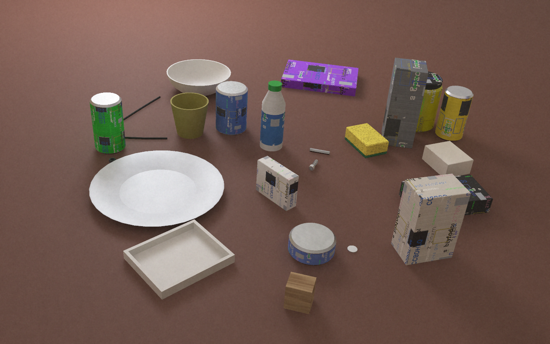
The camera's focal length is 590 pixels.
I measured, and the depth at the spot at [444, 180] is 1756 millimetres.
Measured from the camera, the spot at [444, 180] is 1756 millimetres away.
